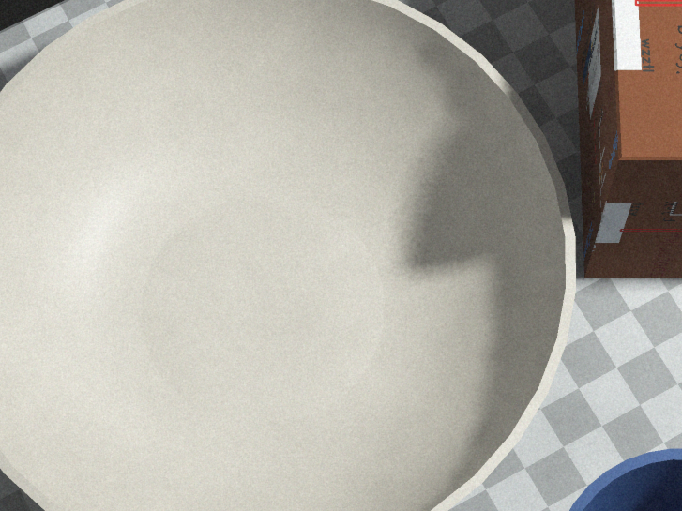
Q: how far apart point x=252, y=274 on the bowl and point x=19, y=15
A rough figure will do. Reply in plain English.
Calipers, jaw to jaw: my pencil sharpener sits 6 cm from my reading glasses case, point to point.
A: A straight line from point x=252, y=274 on the bowl to point x=19, y=15 would be 111 cm long.
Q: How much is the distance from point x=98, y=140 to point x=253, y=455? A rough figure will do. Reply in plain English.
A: Straight-line distance, point x=98, y=140 to point x=253, y=455: 11 cm.
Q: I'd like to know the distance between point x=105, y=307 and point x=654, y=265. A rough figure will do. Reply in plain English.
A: The straight-line distance between point x=105, y=307 and point x=654, y=265 is 17 cm.
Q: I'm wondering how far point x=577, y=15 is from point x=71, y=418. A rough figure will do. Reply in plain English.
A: The segment joining point x=71, y=418 and point x=577, y=15 has a length of 21 cm.
